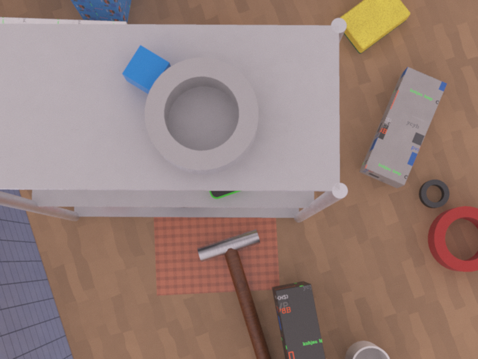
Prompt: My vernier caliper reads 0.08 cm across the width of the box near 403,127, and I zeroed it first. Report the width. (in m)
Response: Roughly 0.08 m. The 0.08 cm figure must have the wrong number or unit.

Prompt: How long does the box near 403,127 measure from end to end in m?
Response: Probably 0.2 m.

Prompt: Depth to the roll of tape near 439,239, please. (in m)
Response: Depth: 1.39 m.

